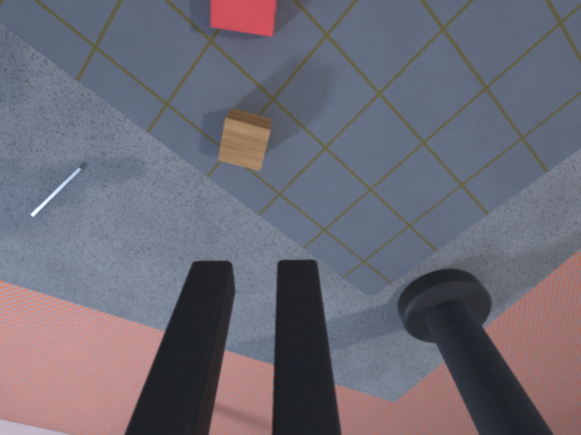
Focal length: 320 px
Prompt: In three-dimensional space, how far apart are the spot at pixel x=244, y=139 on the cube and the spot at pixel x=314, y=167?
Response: approximately 69mm

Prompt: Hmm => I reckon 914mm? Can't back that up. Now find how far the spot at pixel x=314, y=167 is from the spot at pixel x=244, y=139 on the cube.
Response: approximately 69mm

